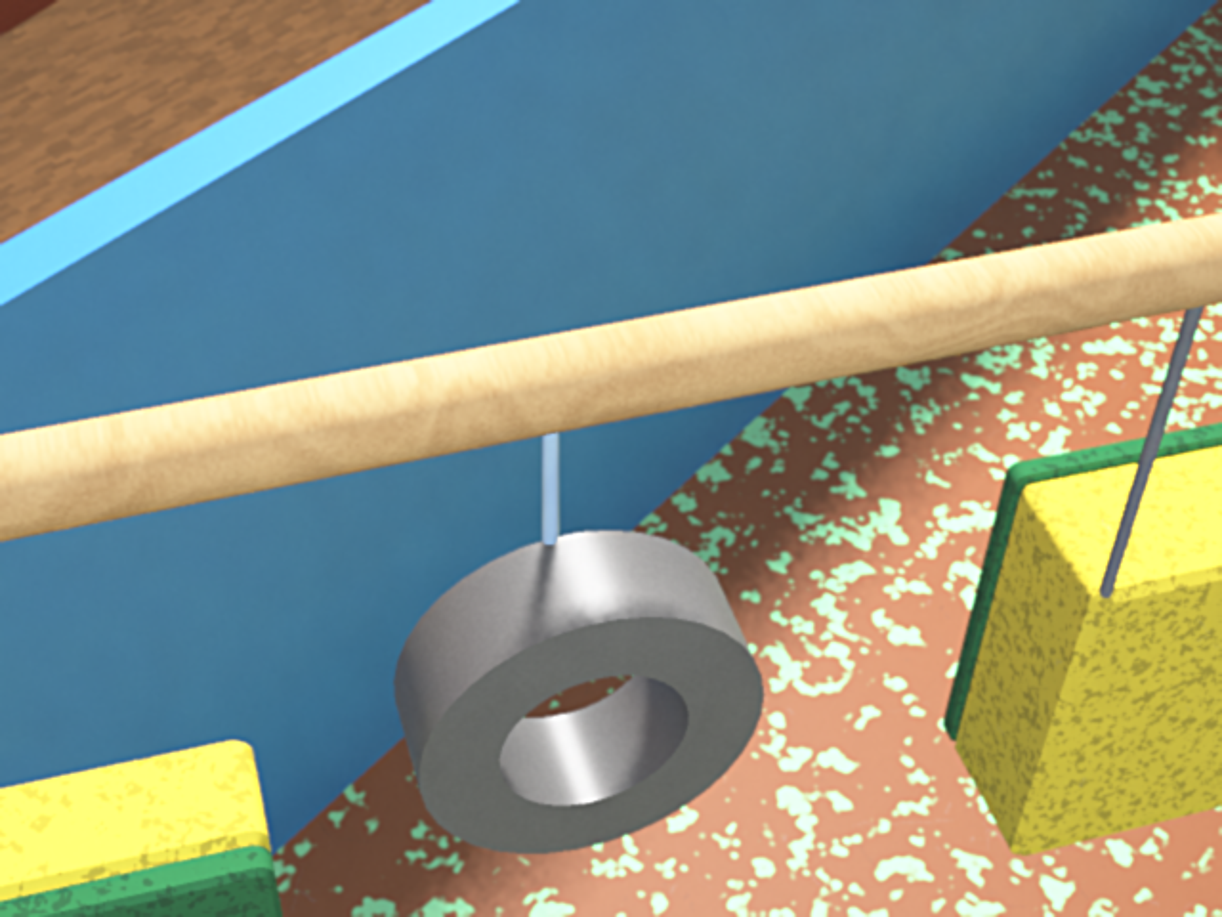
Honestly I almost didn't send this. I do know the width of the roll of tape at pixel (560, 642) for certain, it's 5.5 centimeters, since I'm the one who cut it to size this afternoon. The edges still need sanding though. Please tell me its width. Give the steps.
Actual span = 5.5 cm (your figure)
So the width is 5.5 cm.
